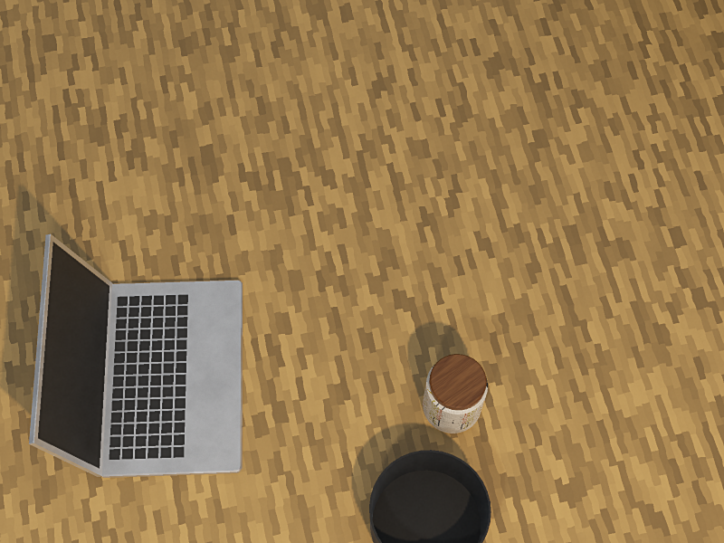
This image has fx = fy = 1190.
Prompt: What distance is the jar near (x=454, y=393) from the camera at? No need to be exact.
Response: 6 ft, roughly.

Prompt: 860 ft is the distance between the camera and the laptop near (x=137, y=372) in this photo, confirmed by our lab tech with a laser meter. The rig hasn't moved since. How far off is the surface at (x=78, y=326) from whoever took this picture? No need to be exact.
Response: 6 ft from the camera.

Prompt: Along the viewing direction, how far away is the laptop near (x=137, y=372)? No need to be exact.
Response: About 6 ft, going by the photo. Is 860 ft a typo?

